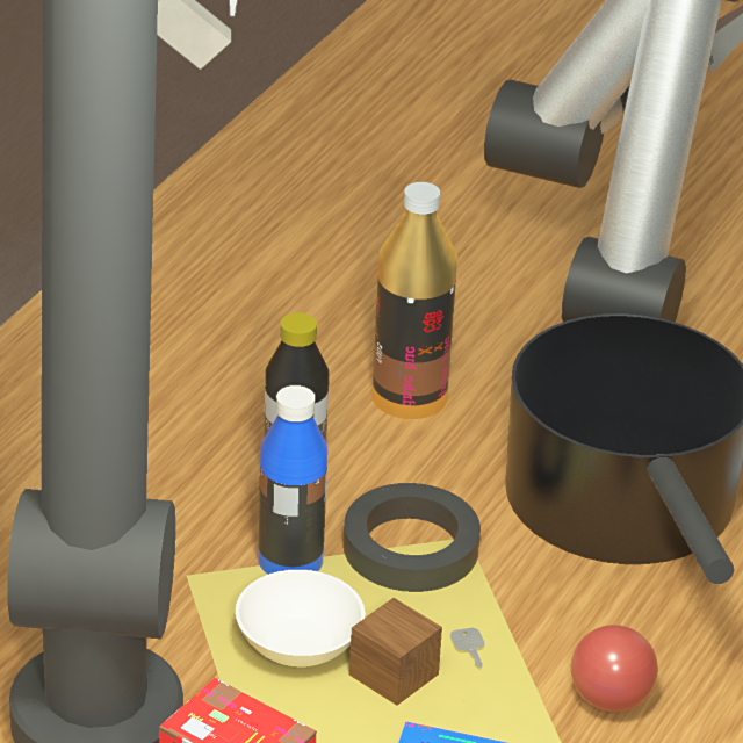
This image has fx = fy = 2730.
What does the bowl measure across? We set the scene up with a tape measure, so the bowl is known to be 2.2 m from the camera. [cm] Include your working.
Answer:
Distance from the camera = 220.0 cm, as given
Opposite edges: (237, 618), (363, 618)
Apparent span = 363 - 237 = 126 px
Actual span = distance from the camera × apparent span / focal length = 220.0 × 126 / 2730 = 10.2 cm
